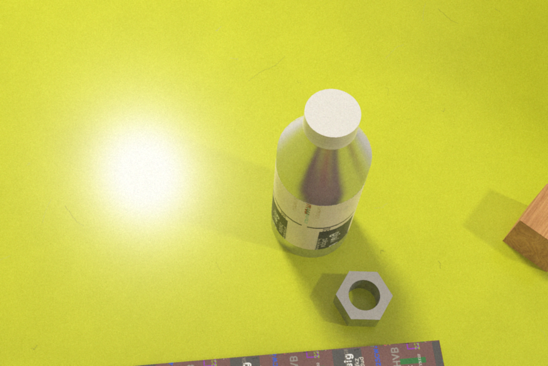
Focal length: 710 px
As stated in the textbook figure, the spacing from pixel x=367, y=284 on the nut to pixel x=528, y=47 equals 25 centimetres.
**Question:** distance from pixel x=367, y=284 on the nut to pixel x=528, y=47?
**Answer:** 25 centimetres

